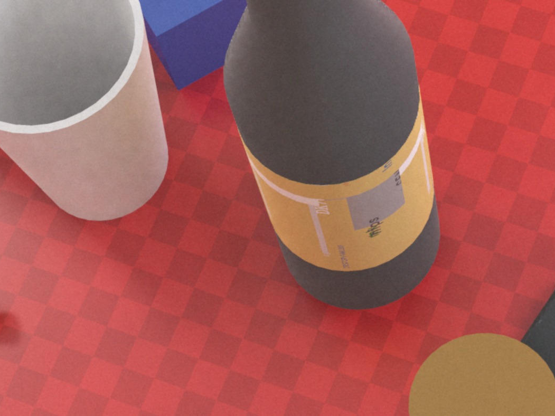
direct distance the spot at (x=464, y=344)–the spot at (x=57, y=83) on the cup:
37.9 cm
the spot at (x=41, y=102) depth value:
73.7 cm
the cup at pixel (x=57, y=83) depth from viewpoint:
73.6 cm
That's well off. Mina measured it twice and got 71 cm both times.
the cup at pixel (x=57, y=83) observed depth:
71 cm
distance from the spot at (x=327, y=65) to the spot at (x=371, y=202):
7.6 cm
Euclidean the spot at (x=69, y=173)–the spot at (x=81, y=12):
5.9 cm
